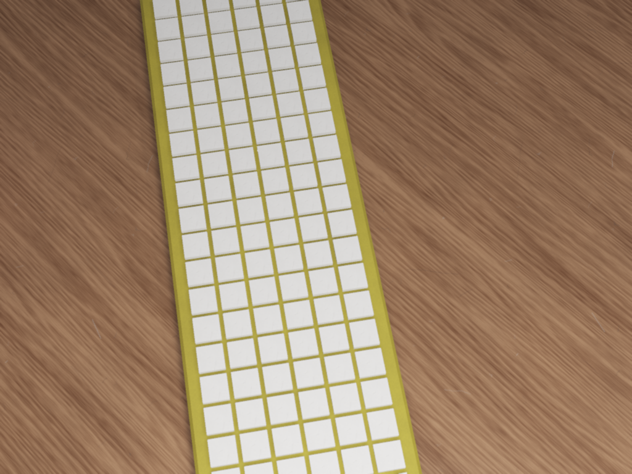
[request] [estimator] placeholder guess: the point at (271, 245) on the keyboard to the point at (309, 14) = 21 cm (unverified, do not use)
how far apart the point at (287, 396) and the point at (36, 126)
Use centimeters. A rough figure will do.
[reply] 26
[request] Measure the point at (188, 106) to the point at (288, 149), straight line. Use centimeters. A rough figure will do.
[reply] 8
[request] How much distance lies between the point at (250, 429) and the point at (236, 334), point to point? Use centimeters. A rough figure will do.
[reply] 6
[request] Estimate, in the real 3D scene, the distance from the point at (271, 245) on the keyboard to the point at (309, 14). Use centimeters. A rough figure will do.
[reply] 18
